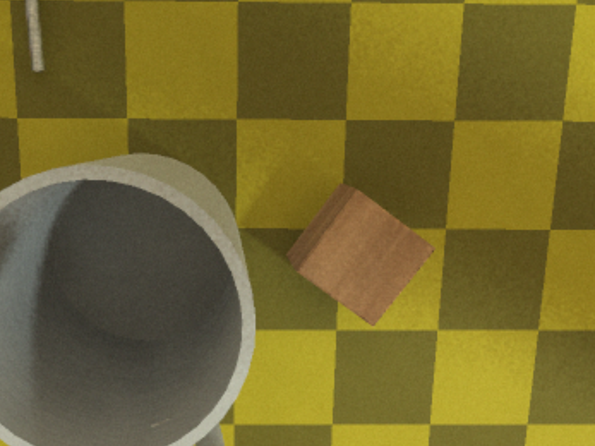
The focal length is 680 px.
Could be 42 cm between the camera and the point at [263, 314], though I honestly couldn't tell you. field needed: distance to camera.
25 cm.
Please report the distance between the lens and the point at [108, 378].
20 cm.
